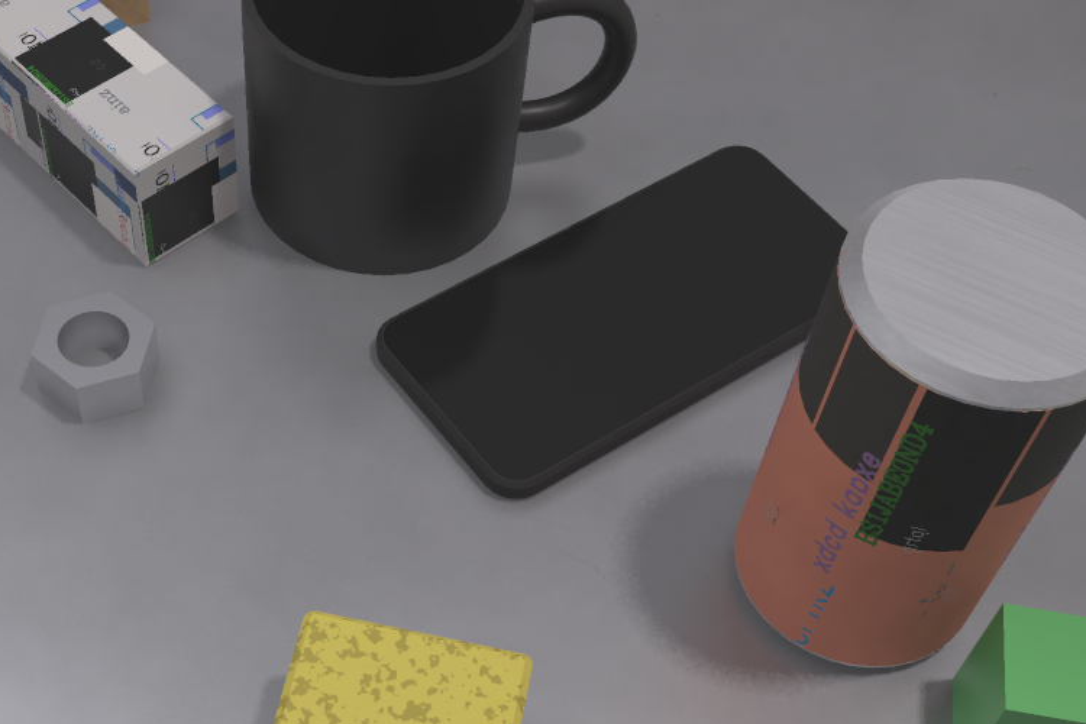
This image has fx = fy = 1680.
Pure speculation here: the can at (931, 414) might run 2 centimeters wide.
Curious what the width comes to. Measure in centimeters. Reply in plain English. The true width of the can at (931, 414) is 6.4 centimeters.
